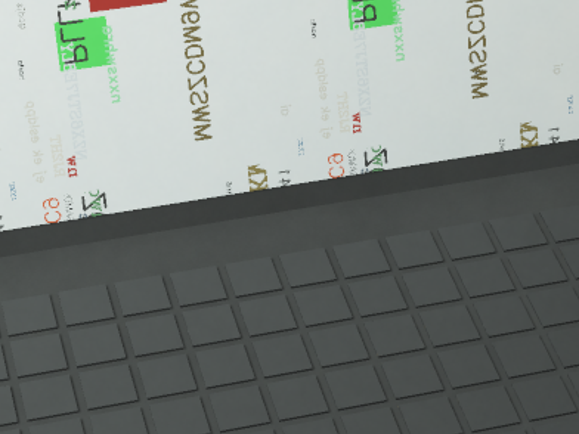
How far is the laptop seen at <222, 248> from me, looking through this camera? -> 649 millimetres.
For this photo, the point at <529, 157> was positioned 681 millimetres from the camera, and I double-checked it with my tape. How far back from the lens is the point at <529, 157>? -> 681 millimetres.
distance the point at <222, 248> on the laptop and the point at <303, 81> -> 64 millimetres.
